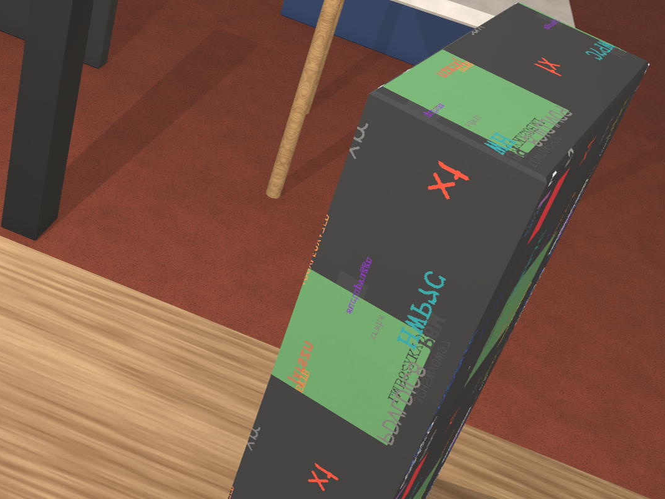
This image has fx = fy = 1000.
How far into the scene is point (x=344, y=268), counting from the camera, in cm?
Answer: 21.5
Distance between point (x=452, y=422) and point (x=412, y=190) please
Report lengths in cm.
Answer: 10.3
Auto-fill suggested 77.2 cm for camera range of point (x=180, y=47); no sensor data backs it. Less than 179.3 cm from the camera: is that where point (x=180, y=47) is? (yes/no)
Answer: no
